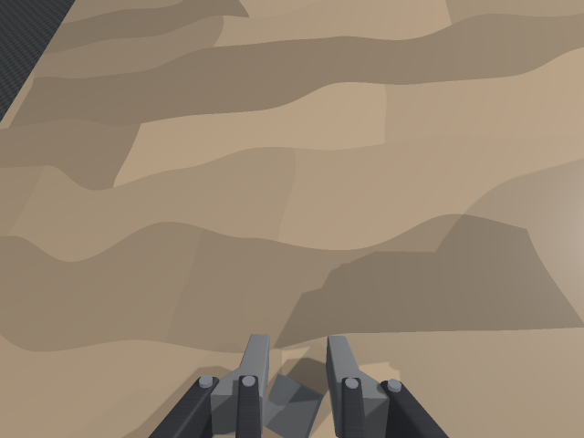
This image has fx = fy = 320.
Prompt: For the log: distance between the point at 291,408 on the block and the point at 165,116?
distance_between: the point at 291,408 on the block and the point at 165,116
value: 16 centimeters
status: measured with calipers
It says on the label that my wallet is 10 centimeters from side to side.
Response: 16 centimeters

